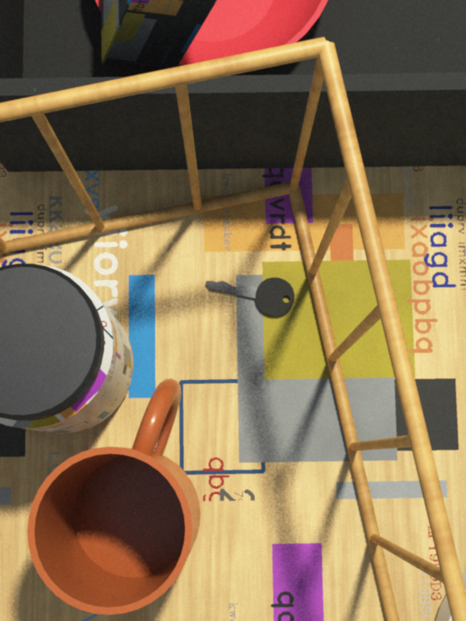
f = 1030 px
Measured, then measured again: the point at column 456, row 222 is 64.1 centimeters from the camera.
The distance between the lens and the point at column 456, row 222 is 64.1 centimeters.
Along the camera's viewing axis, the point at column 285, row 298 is 63.4 centimeters out.
